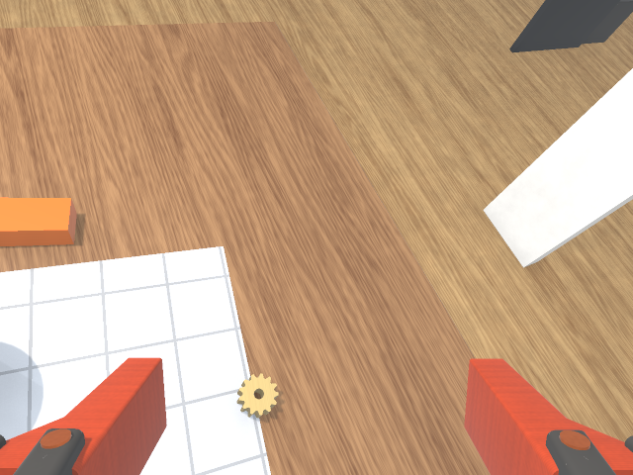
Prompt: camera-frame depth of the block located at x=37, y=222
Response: The block located at x=37, y=222 sits about 30.3 cm away.

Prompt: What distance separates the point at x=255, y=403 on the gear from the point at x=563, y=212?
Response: That's roughly 128.8 cm.

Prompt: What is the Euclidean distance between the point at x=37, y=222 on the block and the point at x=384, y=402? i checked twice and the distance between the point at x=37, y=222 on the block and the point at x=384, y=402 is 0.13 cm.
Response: I think there's been a mix-up: it looks like 28.8 cm, not 0.13 cm.

